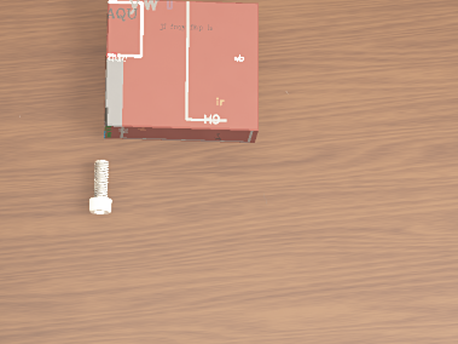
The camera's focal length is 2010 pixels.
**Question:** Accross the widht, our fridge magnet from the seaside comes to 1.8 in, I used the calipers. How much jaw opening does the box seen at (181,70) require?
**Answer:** 3.4 in.

